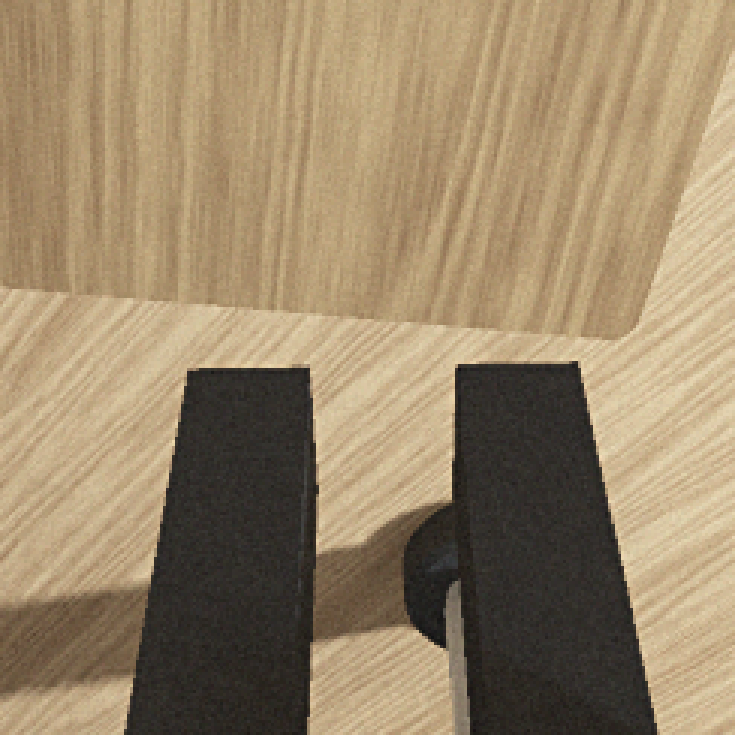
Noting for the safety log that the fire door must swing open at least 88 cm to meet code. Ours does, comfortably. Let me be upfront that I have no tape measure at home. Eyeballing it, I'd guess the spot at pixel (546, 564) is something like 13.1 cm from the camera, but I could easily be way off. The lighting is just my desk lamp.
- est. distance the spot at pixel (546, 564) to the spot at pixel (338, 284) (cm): 29.5
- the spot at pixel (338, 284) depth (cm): 40.3
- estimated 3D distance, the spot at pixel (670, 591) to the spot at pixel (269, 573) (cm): 44.2
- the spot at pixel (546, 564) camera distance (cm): 11.3
